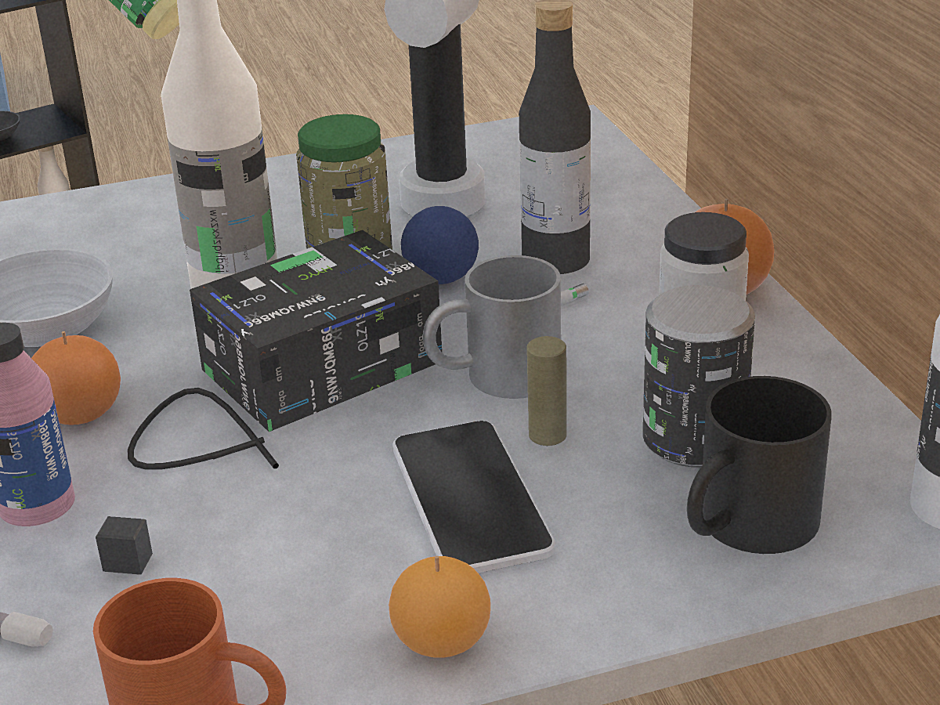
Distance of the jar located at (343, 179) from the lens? 123.9 centimetres
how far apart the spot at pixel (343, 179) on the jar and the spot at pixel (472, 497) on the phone 33.4 centimetres
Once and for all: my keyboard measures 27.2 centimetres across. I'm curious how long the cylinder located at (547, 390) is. 8.1 centimetres
